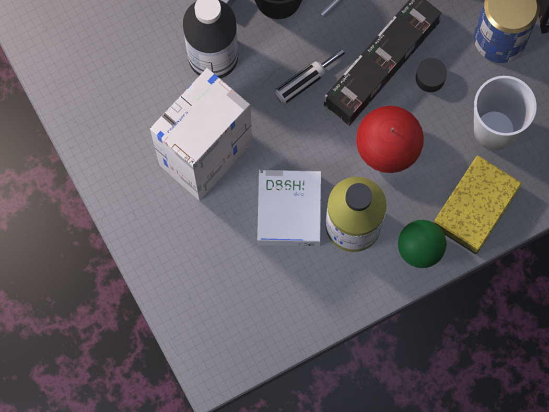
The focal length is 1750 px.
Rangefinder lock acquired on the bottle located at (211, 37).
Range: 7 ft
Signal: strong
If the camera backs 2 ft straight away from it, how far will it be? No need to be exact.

9 ft.

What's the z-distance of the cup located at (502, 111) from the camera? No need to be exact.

About 7 ft.

